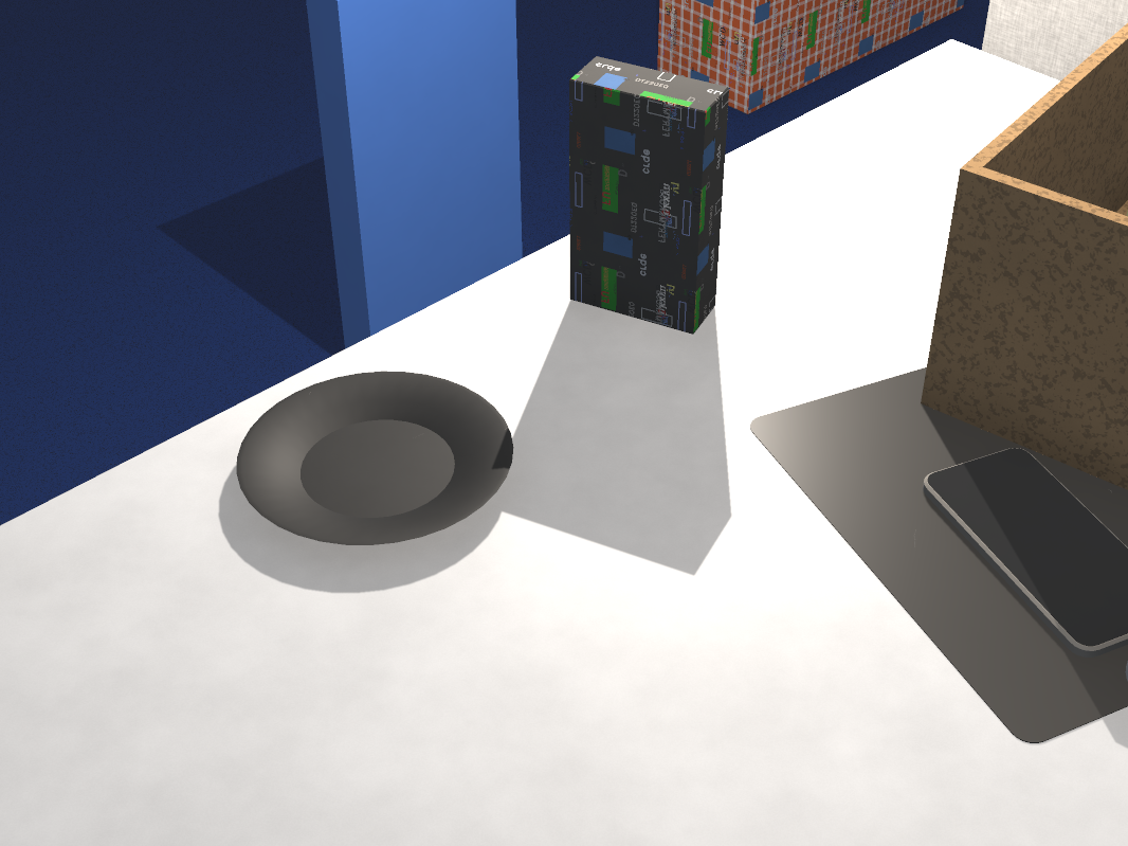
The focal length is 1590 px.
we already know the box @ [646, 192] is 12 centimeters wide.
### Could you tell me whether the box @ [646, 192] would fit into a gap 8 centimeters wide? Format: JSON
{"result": false}

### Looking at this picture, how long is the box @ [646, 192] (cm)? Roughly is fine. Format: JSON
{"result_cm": 20}

